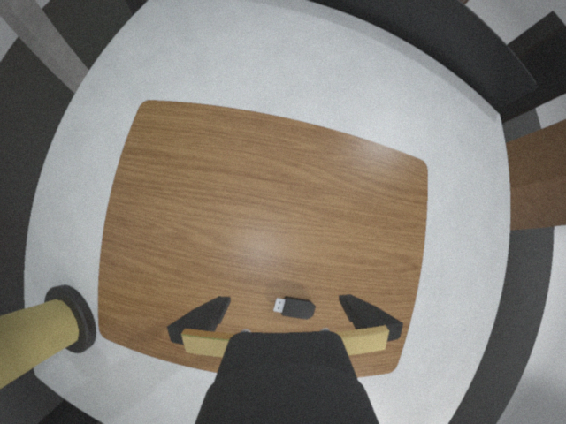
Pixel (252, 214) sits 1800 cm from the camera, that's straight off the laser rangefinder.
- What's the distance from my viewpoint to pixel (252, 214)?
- About 22.6 cm, going by the photo. Is 1800 cm a typo?
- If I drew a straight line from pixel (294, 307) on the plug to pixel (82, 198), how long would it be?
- 28.1 cm.
